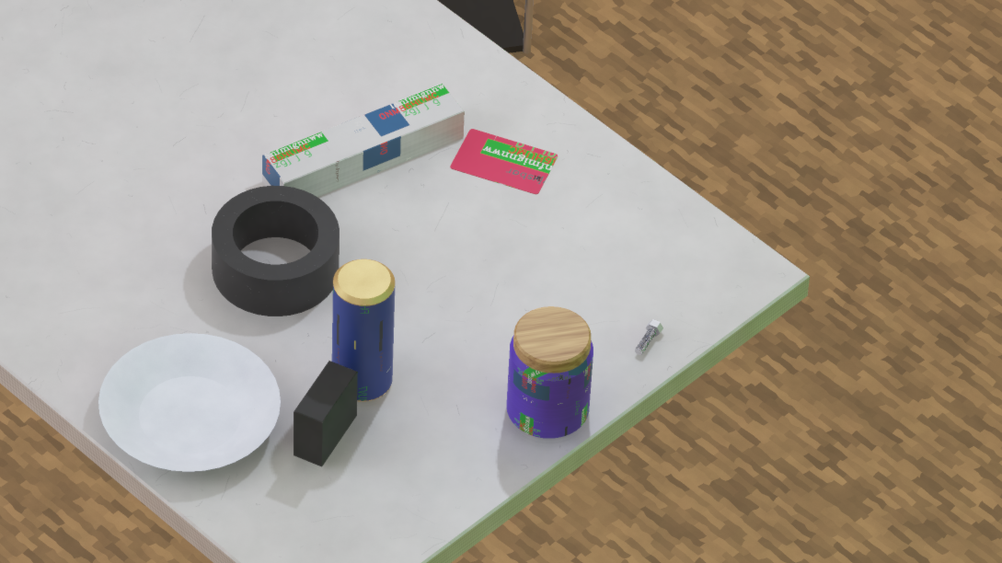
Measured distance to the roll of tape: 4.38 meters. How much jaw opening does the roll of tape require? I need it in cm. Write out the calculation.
Distance = 438.0 cm (from the question)
Edge pixels: (212, 251), (339, 251)
Apparent size = 339 − 212 = 127 px
Focal length ≈ 4990 px
Physical size = distance × apparent size ÷ focal length = 438.0 × 127 ÷ 4990 = 11.1 cm
